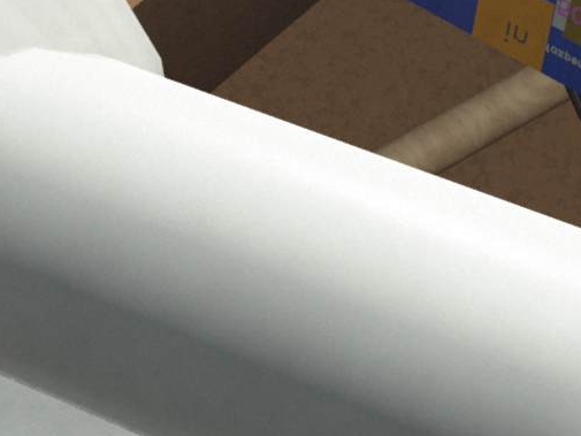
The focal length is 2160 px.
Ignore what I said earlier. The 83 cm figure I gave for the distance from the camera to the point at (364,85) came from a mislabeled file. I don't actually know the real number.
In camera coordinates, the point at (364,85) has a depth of 105.2 cm.
